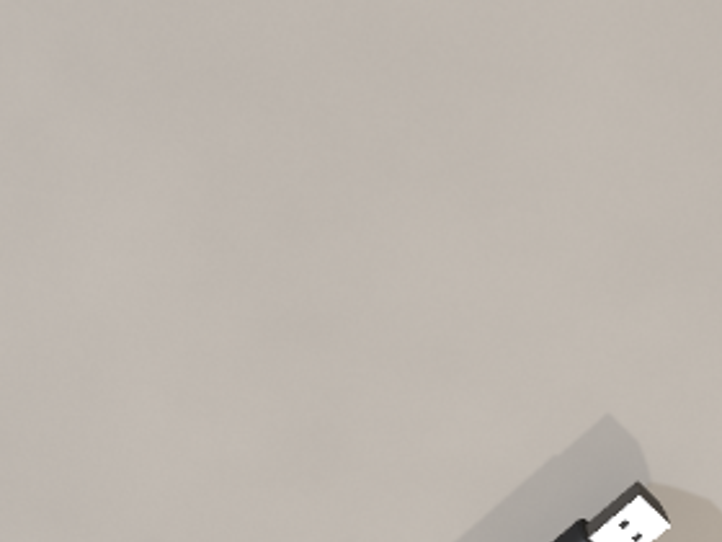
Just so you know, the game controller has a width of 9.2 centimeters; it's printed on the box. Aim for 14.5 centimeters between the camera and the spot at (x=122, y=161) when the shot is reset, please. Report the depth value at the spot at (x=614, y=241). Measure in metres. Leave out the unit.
0.165

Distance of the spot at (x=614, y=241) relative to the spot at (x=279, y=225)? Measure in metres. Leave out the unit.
0.055

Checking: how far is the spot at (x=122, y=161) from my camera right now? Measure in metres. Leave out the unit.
0.17

